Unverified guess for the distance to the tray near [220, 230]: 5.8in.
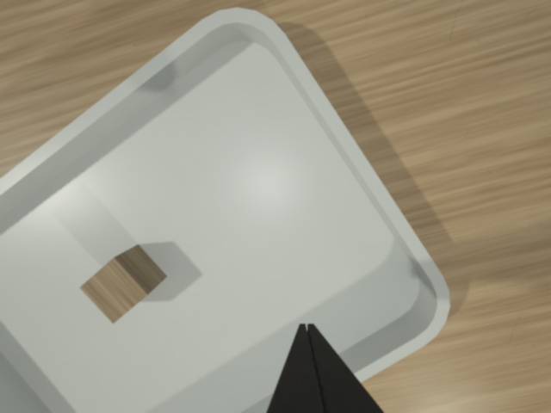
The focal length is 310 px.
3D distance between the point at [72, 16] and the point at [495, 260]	10.8in
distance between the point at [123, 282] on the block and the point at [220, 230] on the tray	2.2in
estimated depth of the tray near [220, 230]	7.1in
